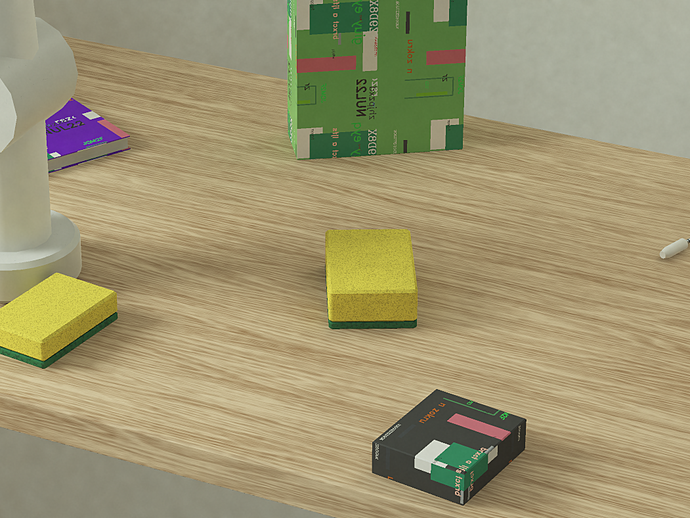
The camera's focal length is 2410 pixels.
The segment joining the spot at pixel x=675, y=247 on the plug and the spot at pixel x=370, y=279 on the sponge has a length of 0.3 m.
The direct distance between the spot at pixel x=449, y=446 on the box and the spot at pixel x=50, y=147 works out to 0.6 m.
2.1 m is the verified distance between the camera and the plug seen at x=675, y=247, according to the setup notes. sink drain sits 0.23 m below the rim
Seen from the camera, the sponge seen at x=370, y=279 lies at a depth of 2 m.
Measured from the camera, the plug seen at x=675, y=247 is 2.1 m away.
